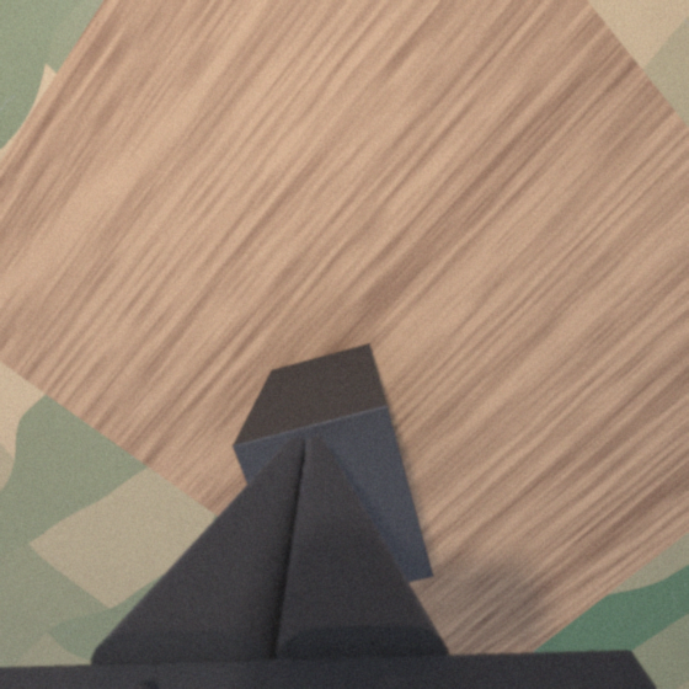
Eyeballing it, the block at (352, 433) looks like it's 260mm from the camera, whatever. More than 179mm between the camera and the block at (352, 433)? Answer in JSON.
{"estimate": false}
